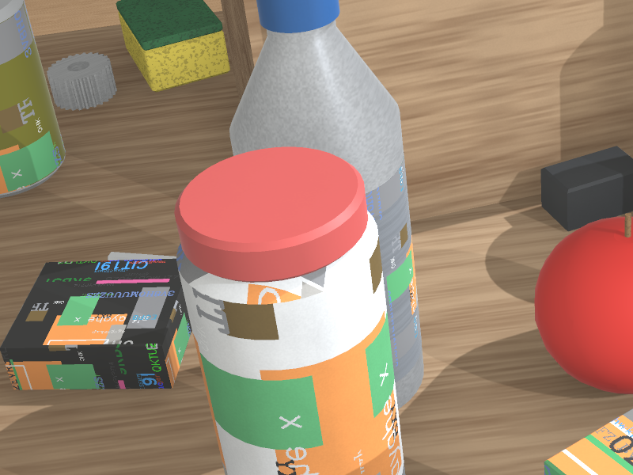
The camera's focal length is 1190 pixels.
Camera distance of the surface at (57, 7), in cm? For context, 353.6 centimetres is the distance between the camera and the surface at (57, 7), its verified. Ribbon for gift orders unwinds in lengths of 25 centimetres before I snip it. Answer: 353.6 centimetres
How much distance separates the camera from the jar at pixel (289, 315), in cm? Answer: about 37.3 centimetres
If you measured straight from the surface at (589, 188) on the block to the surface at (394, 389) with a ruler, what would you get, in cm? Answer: about 21.6 centimetres
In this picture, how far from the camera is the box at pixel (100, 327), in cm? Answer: about 54.4 centimetres
